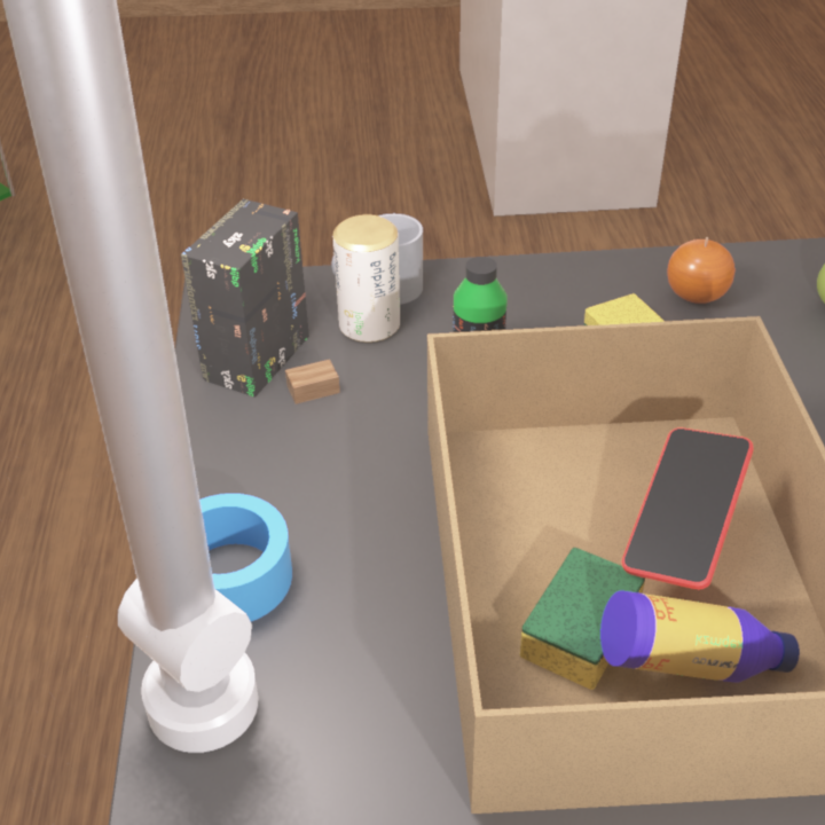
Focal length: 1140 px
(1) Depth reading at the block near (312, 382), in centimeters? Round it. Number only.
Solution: 113
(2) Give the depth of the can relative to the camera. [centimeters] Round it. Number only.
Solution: 115
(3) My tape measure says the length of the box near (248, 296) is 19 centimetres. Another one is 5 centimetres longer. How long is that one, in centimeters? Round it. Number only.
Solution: 24
